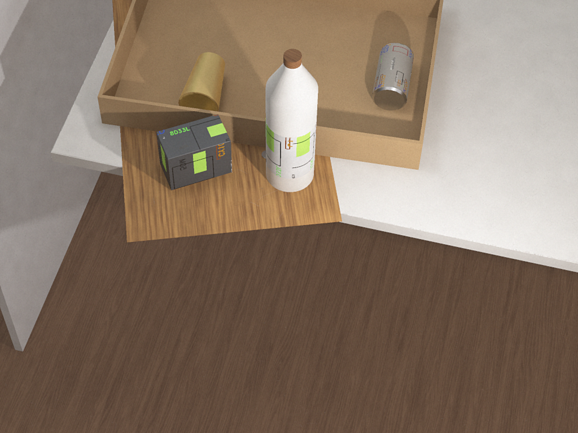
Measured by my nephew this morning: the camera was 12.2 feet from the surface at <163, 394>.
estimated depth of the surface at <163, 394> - 12.2 feet
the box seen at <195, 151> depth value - 9 feet
